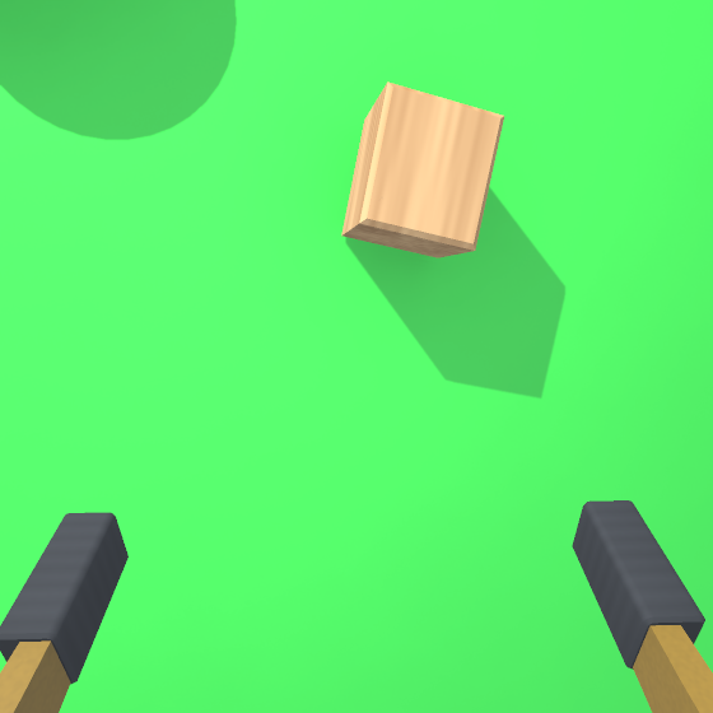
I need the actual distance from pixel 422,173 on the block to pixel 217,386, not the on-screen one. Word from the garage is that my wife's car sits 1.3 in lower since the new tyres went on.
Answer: 3.3 in
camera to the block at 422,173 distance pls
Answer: 5.3 in
